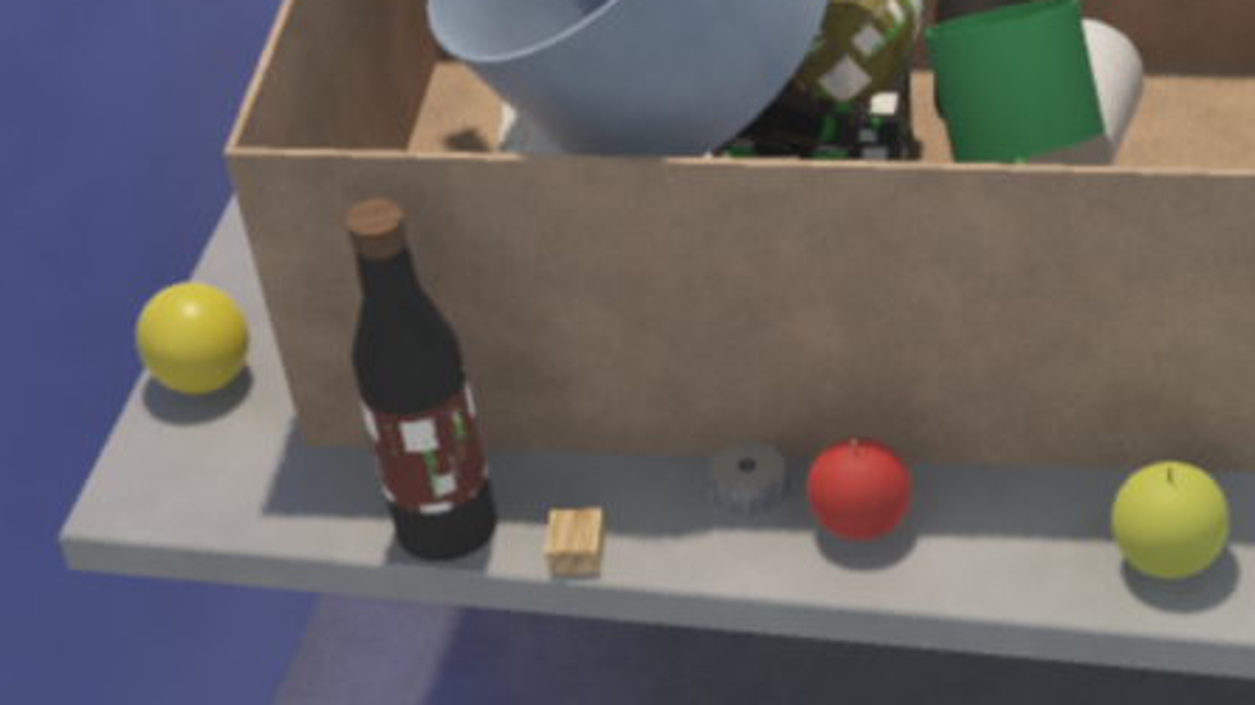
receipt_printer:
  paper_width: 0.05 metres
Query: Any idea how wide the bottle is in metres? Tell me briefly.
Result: Close to 0.06 m.
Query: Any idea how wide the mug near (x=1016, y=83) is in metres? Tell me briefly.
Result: That'd be about 0.09 m.
